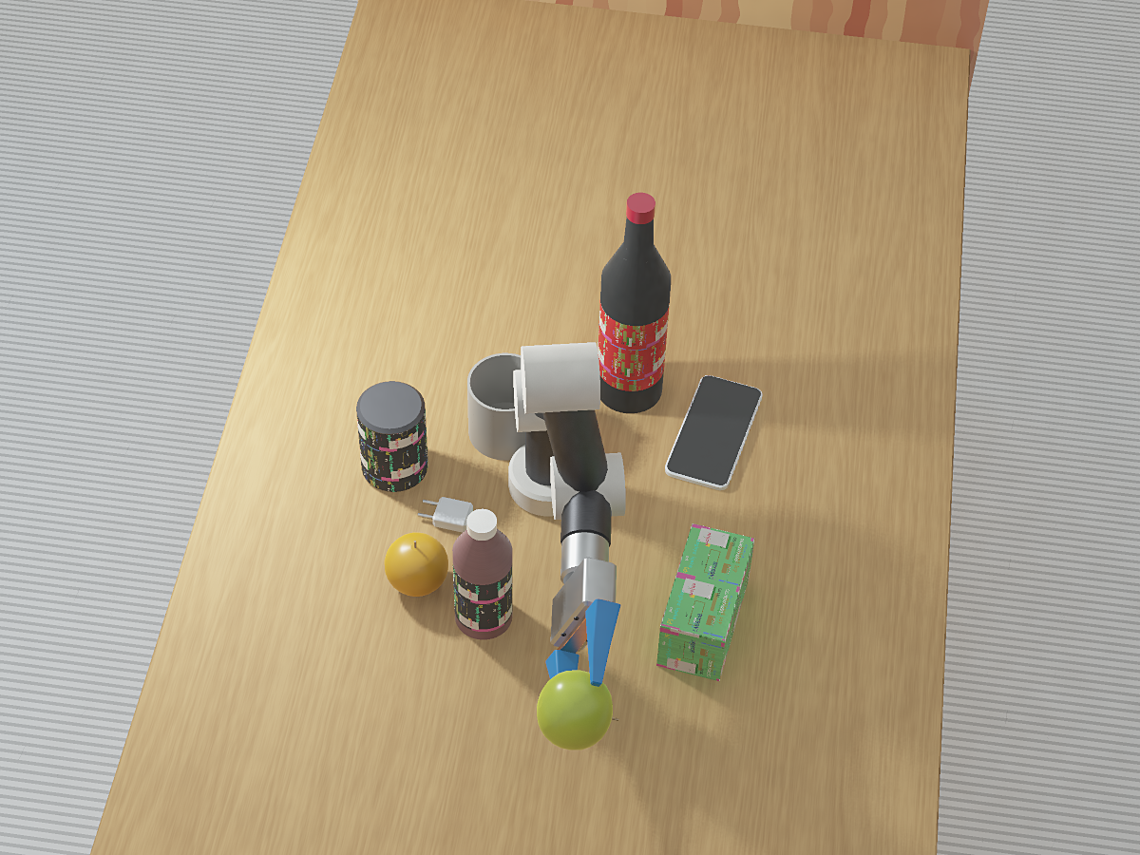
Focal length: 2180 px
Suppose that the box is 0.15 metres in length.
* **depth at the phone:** 2.41 metres
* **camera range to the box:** 2.19 metres
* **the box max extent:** 0.15 metres
